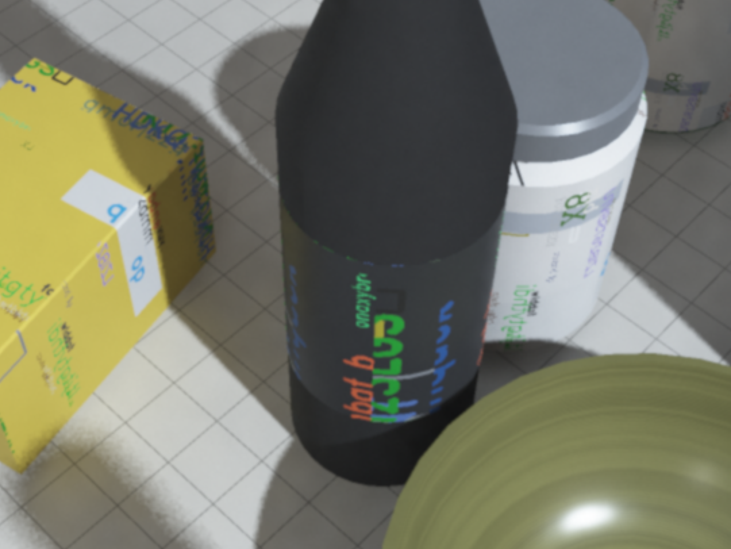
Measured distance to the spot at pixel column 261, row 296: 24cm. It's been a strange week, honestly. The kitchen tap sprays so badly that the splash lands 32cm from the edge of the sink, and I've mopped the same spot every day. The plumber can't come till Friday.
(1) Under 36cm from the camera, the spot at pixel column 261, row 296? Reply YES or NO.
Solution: YES
